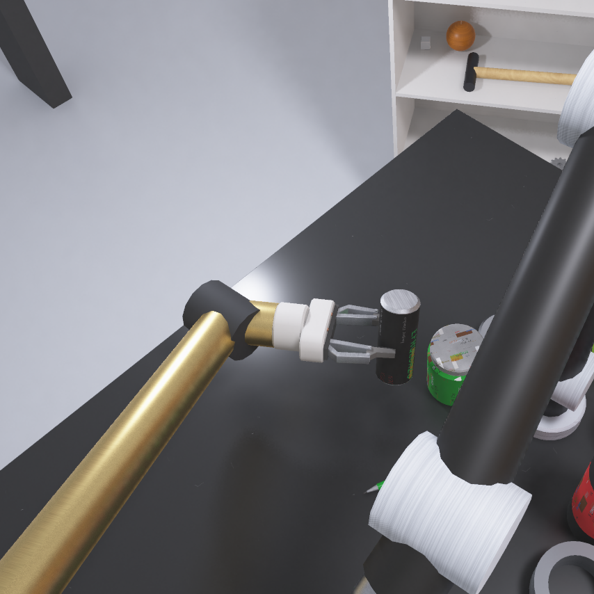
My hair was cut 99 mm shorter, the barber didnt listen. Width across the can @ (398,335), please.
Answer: 51 mm
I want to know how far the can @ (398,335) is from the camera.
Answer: 952 mm
